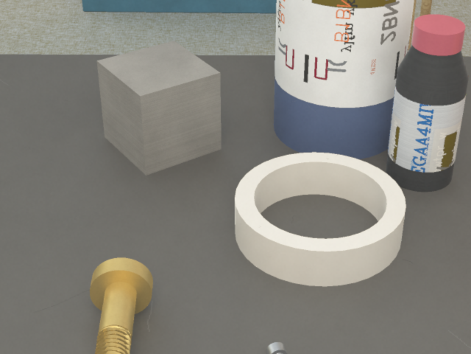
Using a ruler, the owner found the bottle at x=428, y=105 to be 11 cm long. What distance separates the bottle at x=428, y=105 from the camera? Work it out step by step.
Physical size ≈ 11.0 cm, as given
Opposite edges: (414, 190), (442, 14)
Apparent size = √((442 - 414)² + (190 - 14)²) = 178 px
Focal length ≈ 840 px
Distance from the camera = focal length · physical size / apparent size = 840 · 11.0 / 178 = 51.9 cm
